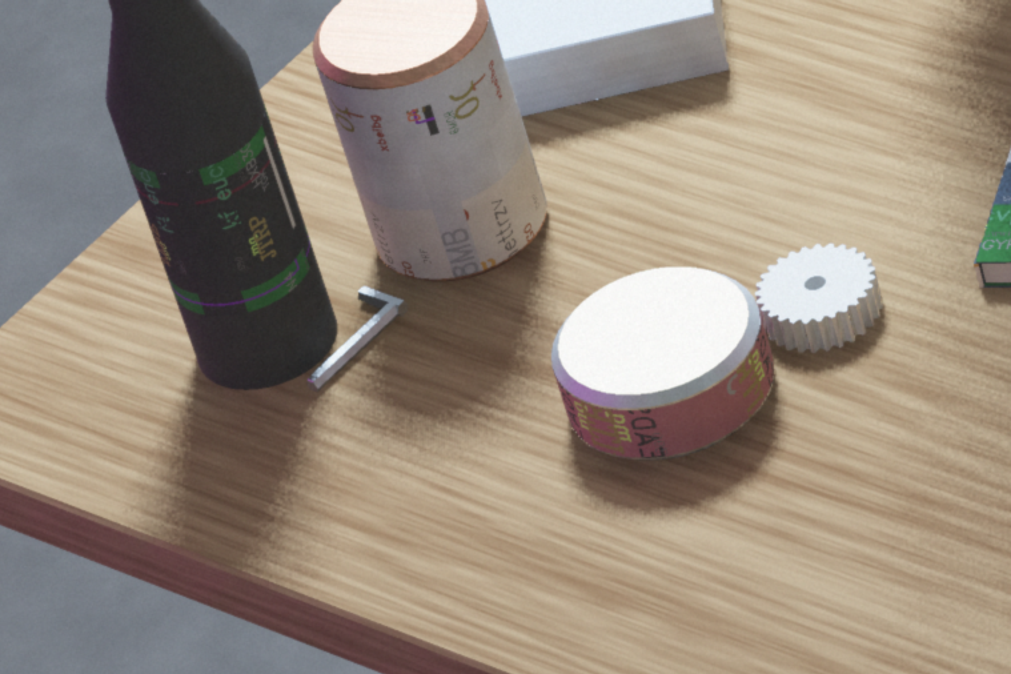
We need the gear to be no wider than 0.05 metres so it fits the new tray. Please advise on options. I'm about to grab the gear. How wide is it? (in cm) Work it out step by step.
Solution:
Distance from the camera: about 265.1 cm
Opposite edges: (761, 313), (877, 282)
Apparent size = sqrt((877 - 761)^2 + (313 - 282)^2) = 120 px
Focal length: about 6640 px
Physical size = distance from the camera * apparent size / focal length = 265.1 * 120 / 6640 = 4.8 cm
